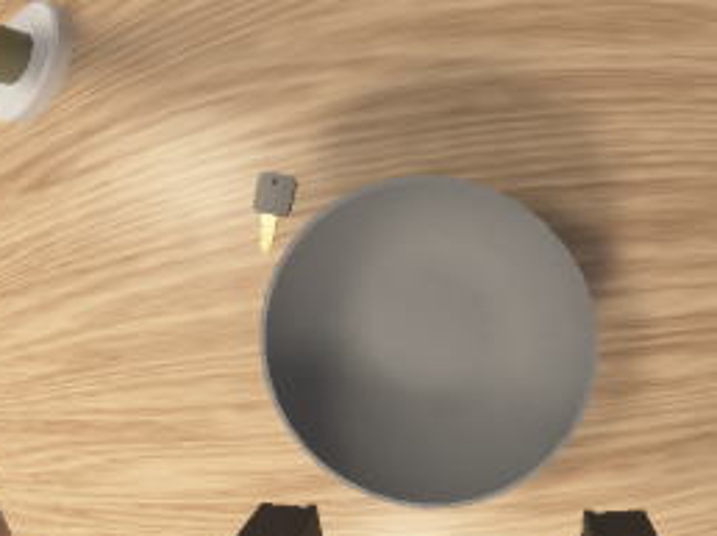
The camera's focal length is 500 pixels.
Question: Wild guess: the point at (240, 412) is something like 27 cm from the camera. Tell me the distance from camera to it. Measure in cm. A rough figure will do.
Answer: 28

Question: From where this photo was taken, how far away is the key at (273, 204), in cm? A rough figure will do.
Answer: 27

